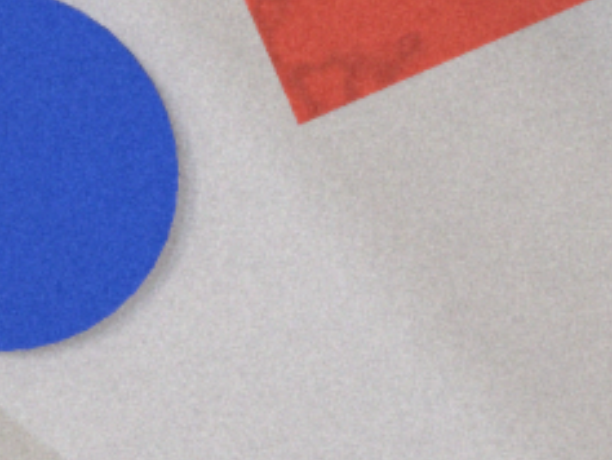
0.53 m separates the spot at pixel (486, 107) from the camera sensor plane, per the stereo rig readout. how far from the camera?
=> 0.53 m
